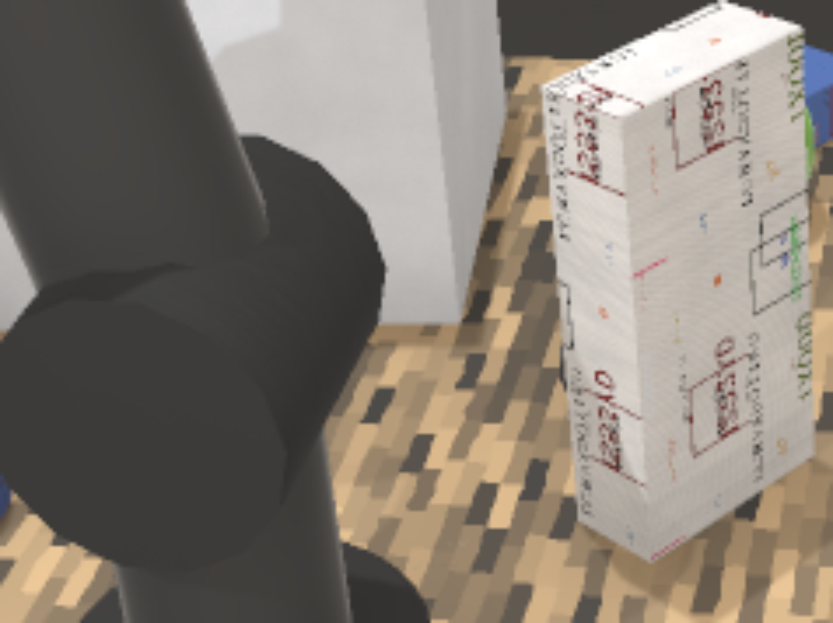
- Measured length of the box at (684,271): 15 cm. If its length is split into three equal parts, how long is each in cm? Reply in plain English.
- That would be 5 cm.
